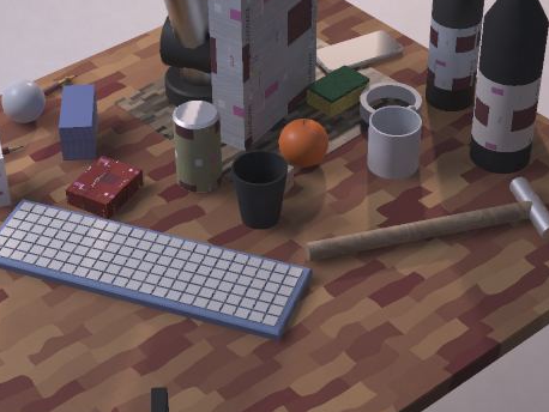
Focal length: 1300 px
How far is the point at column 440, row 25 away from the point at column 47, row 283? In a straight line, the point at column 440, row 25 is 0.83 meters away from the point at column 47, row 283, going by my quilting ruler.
I get 0.83 meters.
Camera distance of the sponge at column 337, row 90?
The camera is 2.4 meters from the sponge at column 337, row 90.
